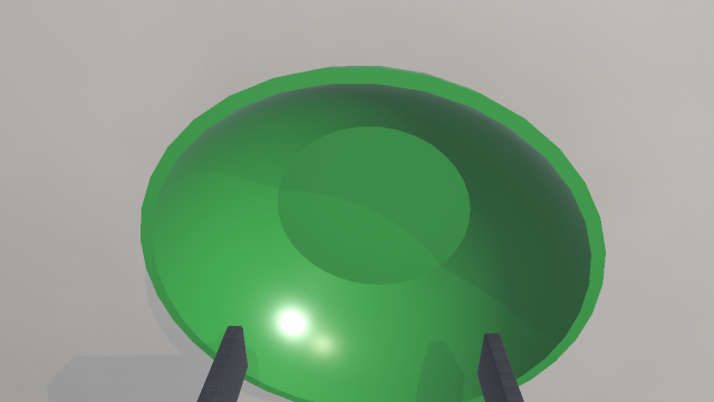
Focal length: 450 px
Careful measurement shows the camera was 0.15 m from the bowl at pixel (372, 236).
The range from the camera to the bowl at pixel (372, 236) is 0.15 m.
